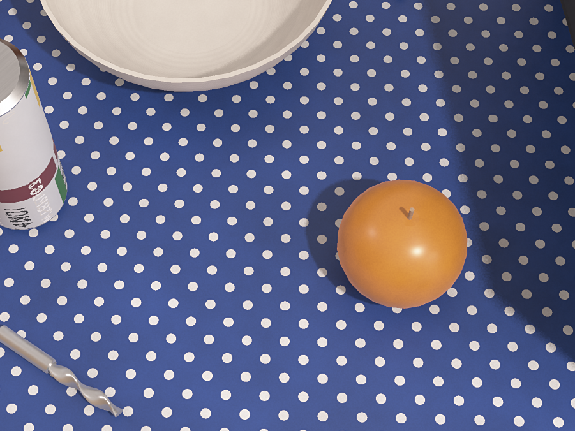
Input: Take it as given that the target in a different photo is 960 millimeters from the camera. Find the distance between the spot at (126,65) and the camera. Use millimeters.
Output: 684 millimeters
